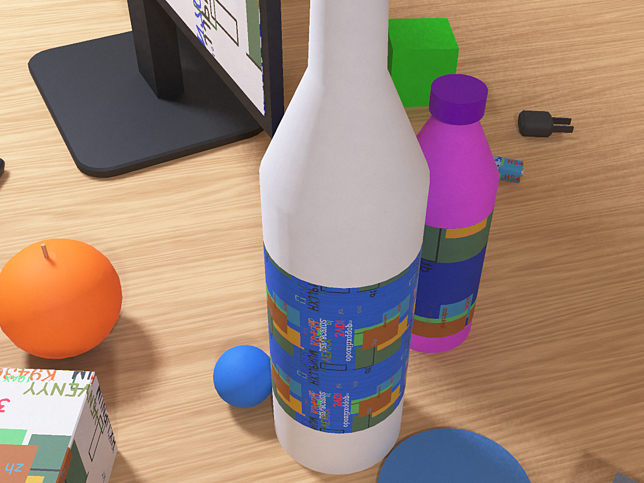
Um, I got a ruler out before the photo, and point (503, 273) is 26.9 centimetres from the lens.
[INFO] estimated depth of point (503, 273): 26.9 centimetres.
